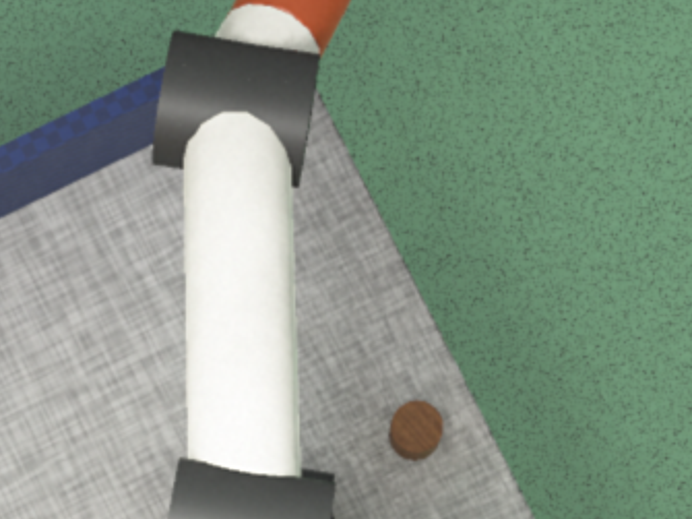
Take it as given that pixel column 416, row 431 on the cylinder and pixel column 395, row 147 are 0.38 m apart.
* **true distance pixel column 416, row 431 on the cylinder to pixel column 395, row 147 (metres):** 0.38
